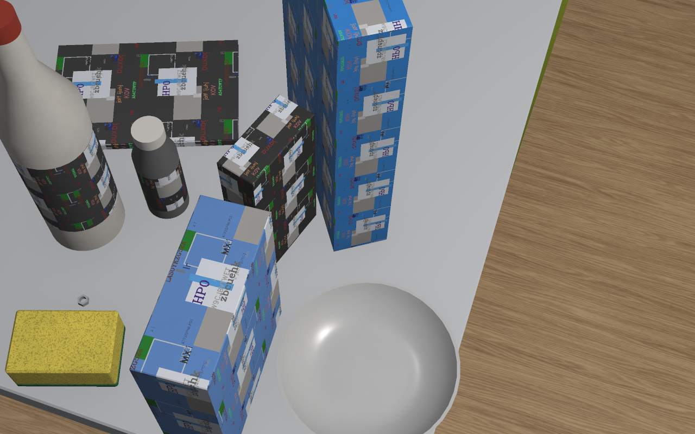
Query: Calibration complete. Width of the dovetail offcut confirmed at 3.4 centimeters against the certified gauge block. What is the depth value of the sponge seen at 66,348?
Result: Approximately 81.4 centimeters.
